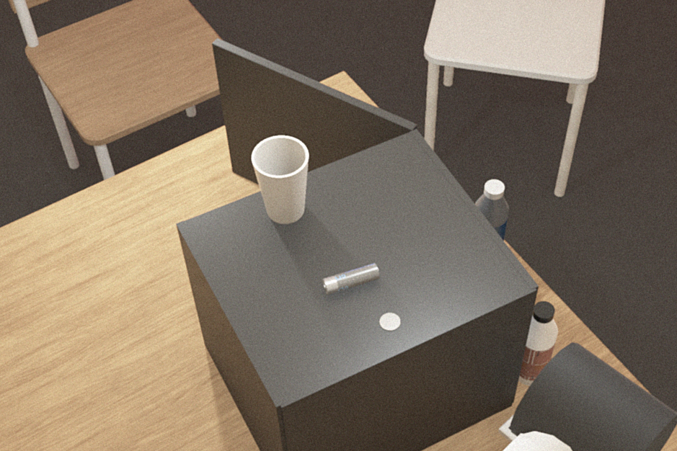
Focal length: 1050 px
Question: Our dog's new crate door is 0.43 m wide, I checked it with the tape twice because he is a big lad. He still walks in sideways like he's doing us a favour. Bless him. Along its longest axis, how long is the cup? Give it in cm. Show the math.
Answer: Distance from the camera ≈ 137.4 cm
Opposite edges: (280, 136), (280, 222)
Apparent span = 222 - 136 = 86 px
Actual span = distance from the camera * apparent span / focal length = 137.4 * 86 / 1050 = 11.3 cm
